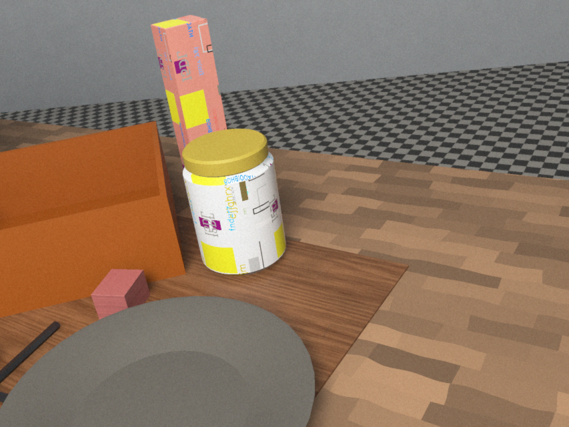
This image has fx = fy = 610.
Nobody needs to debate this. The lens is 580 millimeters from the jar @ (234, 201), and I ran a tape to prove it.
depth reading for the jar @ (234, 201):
580 millimeters
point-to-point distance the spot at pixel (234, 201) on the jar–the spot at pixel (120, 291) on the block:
138 millimeters
